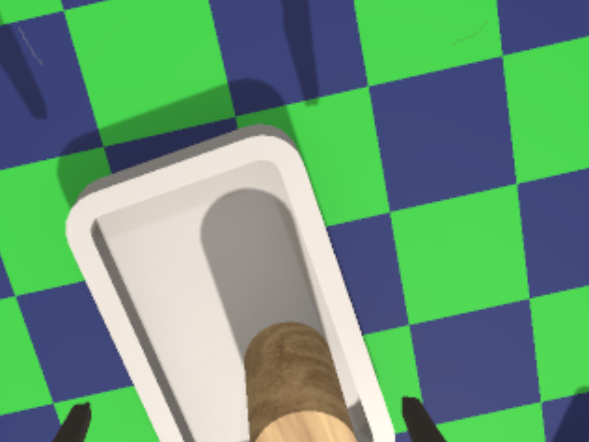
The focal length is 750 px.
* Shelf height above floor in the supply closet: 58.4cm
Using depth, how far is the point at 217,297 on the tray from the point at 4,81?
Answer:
about 8.7cm
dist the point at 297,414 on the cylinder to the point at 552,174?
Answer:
about 10.7cm
